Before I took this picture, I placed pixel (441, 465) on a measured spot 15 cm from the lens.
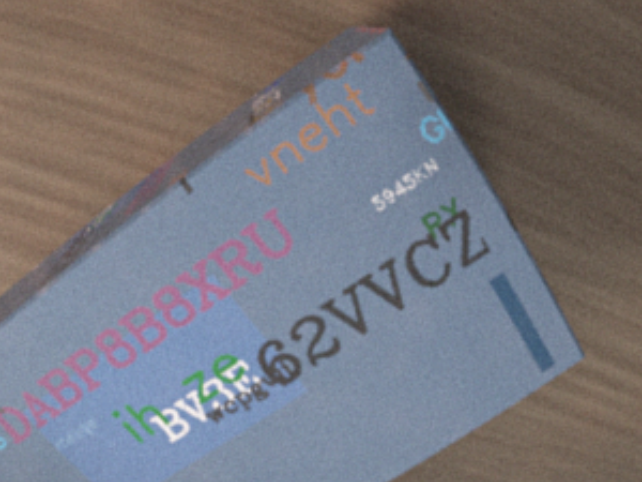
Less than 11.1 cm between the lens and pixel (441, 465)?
no
